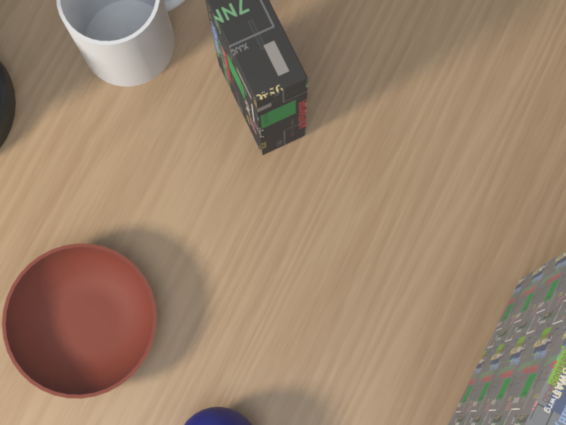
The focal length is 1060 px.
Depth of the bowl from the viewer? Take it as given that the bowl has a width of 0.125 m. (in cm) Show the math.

True span = 12.5 cm (your figure)
Opposite edges: (23, 376), (134, 265)
Span in the image = sqrt((134 - 23)**2 + (376 - 265)**2) = 157 px
Distance from the camera = focal length * true span / span in the image = 1060 * 12.5 / 157 = 84.4 cm
